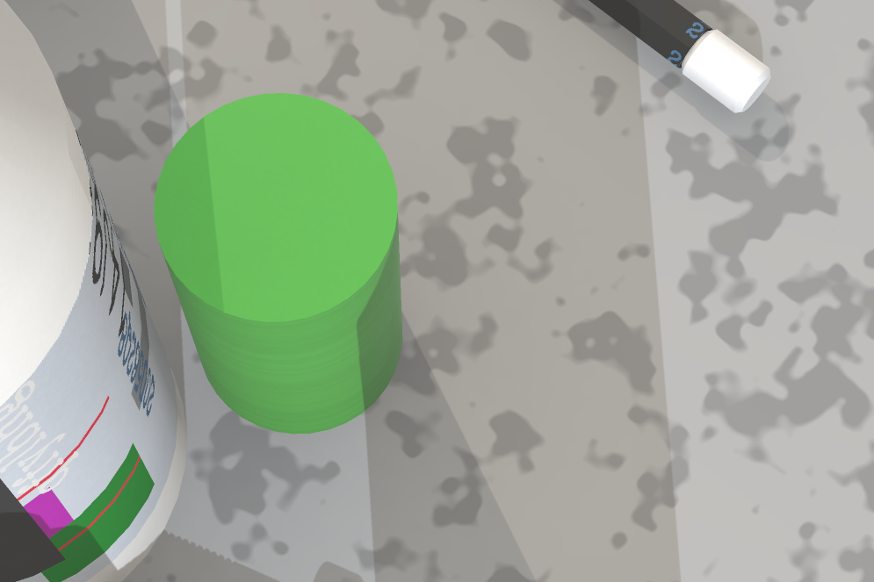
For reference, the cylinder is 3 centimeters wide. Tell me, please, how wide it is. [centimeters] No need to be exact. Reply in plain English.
You said it's 3 centimeters.

